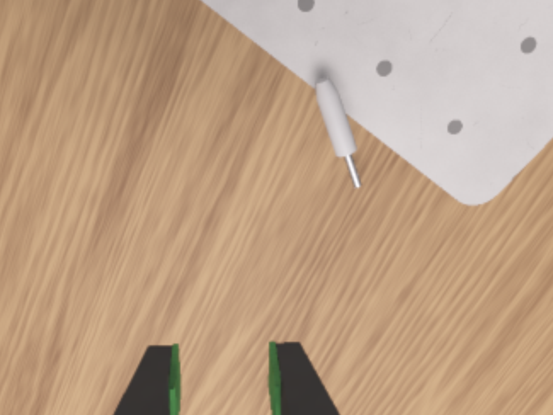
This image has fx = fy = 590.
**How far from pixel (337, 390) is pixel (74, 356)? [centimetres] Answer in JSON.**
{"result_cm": 14.5}

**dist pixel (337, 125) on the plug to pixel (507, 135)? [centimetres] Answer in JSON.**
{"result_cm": 8.2}

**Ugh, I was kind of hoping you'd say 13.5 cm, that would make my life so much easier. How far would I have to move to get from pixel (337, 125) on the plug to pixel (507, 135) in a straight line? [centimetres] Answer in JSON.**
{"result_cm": 8.2}

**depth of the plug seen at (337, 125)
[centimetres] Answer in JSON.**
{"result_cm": 25.9}

